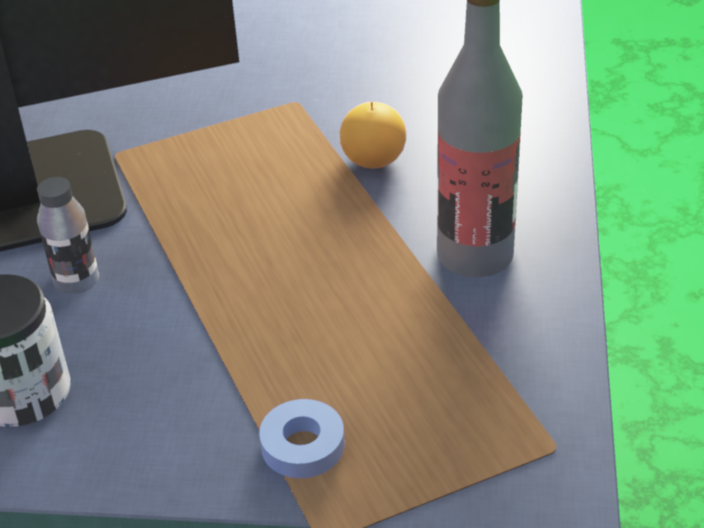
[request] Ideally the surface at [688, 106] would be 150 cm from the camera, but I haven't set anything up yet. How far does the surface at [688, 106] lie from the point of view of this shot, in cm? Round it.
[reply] I'd say 256 cm.
